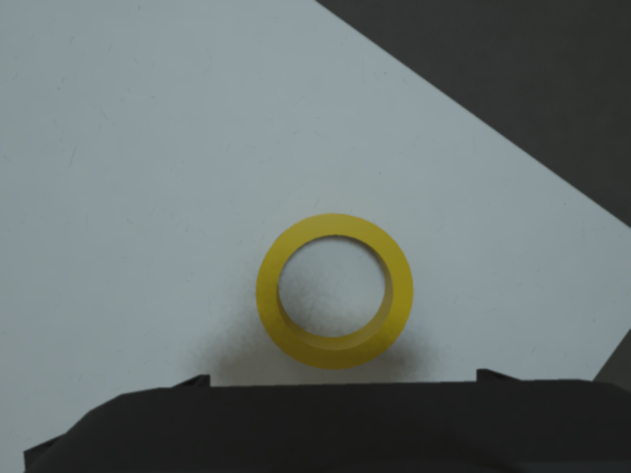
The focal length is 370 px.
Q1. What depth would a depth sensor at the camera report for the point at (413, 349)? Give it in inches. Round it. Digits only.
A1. 11

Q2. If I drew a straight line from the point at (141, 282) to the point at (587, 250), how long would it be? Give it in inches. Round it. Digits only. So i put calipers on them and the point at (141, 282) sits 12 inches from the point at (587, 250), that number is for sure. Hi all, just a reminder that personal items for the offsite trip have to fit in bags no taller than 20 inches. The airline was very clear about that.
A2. 12

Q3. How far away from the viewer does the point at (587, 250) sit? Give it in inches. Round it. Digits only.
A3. 10

